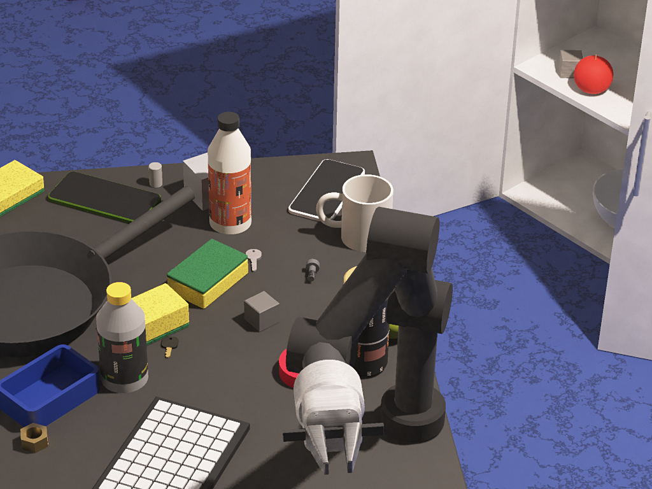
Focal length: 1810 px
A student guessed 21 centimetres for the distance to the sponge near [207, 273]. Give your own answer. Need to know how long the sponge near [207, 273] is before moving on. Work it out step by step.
Depth ~ 248.8 cm
Edge pixels: (179, 295), (235, 249)
Apparent size = sqrt((235 - 179)**2 + (295 - 249)**2) = 72 px
Real size = depth * apparent size / focal length = 248.8 * 72 / 1810 = 9.9 cm
